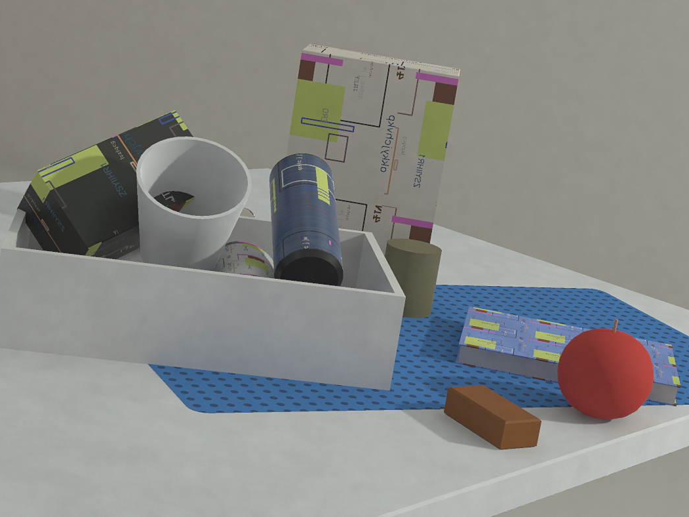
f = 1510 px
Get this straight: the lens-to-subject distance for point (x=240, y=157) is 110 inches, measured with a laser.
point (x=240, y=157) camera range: 110 inches
